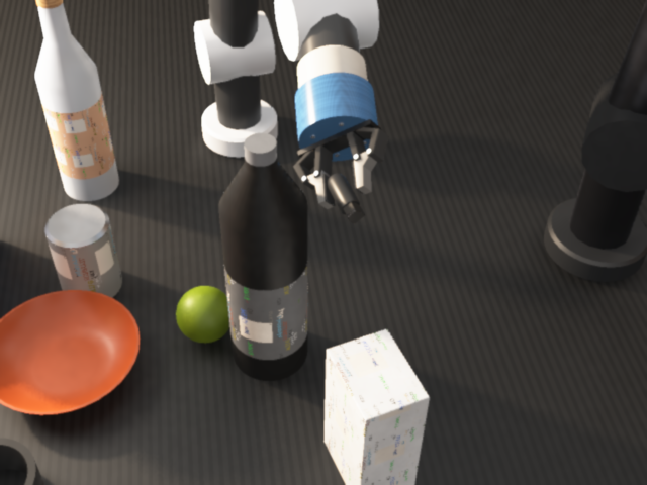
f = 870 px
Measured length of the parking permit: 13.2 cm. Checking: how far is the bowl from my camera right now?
I'd say 101.7 cm.

